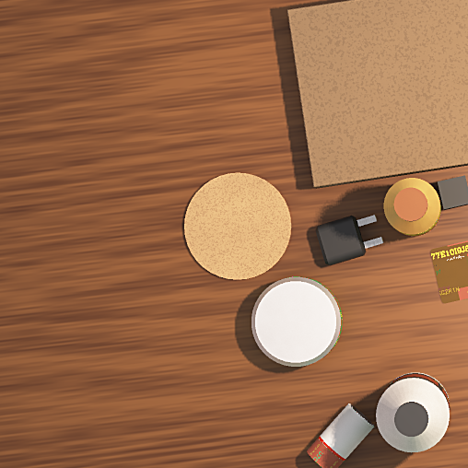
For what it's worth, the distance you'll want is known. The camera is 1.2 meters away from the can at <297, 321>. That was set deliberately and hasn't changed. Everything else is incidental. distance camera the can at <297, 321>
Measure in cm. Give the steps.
Distance from the camera ≈ 120.0 cm (your figure)
Answer: 120.0 cm
